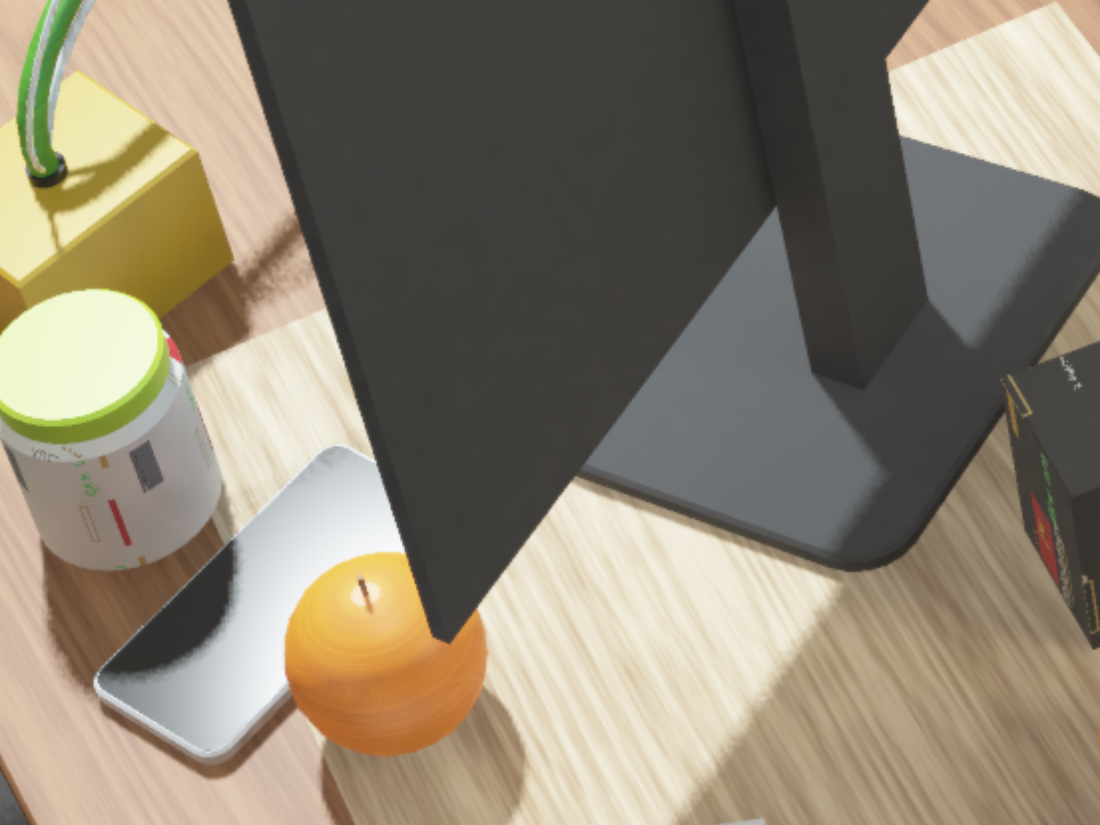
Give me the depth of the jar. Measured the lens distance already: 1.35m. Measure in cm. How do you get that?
Depth: about 135.0 cm (as stated)
There's nothing to calculate: the depth is 135.0 cm.
